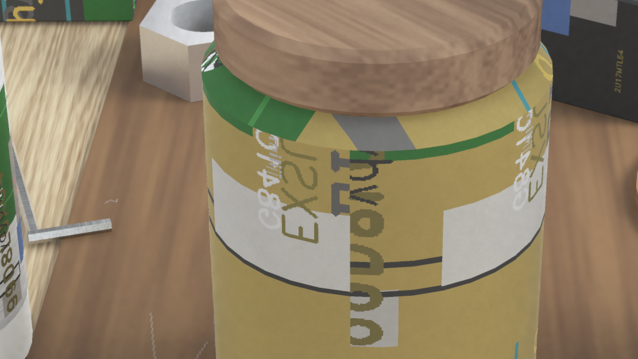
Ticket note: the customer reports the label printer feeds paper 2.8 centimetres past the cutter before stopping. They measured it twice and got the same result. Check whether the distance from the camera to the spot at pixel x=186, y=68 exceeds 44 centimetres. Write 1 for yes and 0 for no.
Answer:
1
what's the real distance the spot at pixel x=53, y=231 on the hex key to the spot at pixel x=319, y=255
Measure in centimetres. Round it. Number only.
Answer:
15
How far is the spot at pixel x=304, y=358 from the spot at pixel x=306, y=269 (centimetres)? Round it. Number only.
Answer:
2
